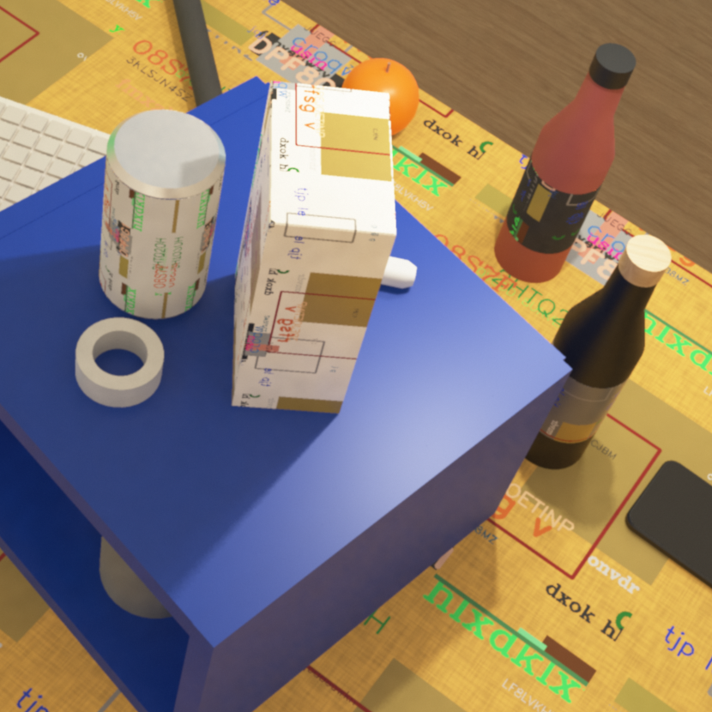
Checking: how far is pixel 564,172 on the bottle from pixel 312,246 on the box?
16.3 inches
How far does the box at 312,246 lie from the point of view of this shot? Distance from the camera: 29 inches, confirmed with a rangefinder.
29 inches
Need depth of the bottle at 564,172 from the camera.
43.1 inches
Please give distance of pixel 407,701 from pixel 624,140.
65.8 inches
